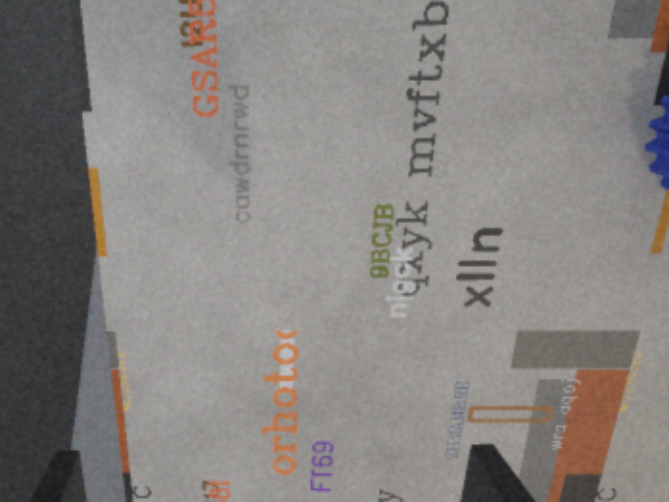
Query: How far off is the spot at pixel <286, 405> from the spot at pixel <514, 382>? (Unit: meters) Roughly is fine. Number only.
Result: 0.1
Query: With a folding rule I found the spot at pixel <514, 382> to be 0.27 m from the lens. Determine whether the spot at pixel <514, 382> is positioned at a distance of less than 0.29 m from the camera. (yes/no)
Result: yes
